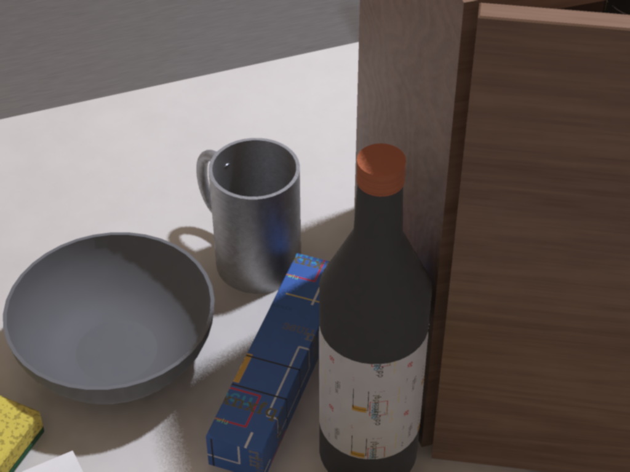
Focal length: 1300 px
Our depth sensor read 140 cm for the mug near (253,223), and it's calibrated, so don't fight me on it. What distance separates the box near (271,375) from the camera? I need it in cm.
The camera is 133.4 cm from the box near (271,375).

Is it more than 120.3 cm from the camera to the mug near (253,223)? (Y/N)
Y.

